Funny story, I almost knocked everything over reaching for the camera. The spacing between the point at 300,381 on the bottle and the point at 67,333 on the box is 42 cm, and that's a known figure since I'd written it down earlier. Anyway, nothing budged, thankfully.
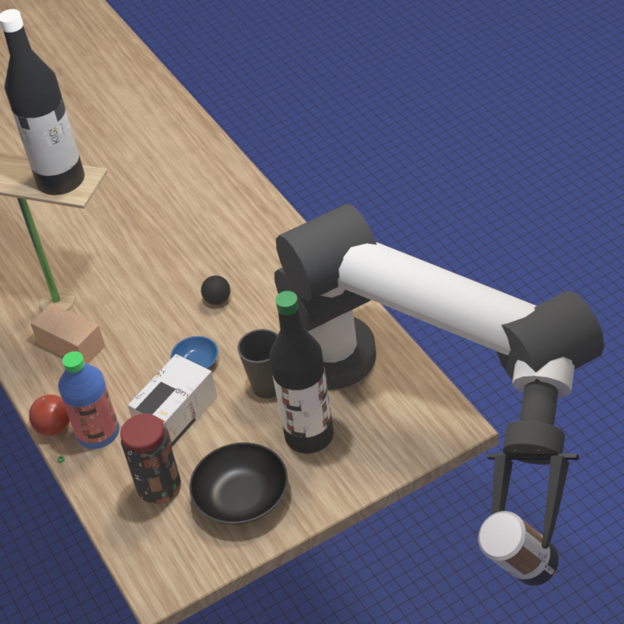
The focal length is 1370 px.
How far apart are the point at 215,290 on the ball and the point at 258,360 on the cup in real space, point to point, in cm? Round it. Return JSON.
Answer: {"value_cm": 16}
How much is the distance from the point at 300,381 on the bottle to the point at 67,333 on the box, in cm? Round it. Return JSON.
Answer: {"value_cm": 42}
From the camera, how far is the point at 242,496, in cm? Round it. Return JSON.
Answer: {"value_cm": 180}
